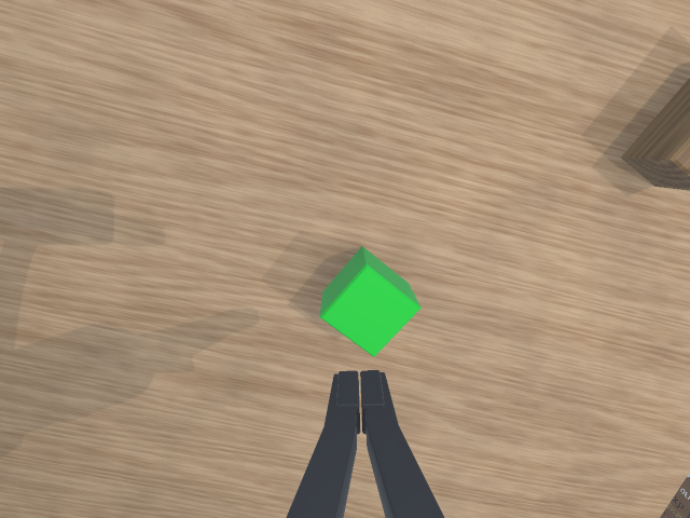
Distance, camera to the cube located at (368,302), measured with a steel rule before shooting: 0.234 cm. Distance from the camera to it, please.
Roughly 0.234m. The 0.234 cm figure must have the wrong number or unit.
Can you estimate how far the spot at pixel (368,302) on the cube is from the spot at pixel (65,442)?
Looks like 0.308m.
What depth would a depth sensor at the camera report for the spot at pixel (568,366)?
Close to 0.304m.
